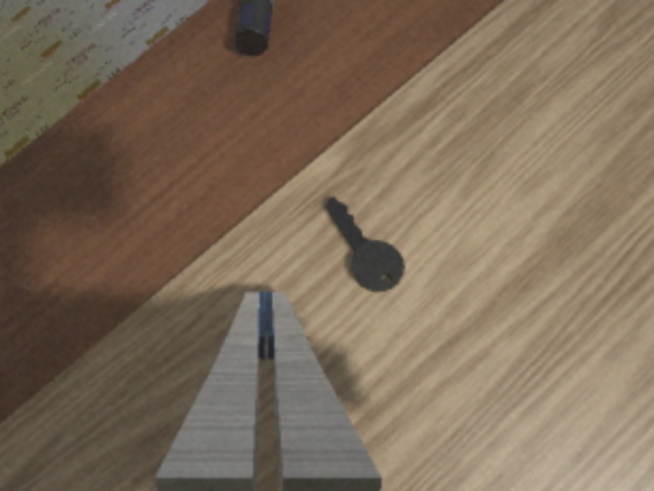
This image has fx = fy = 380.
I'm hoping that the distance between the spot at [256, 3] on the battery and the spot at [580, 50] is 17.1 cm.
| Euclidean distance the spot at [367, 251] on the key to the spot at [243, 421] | 9.4 cm |
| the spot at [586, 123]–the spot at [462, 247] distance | 7.6 cm |
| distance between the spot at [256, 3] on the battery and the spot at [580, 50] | 15.4 cm |
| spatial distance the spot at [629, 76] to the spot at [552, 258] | 9.2 cm |
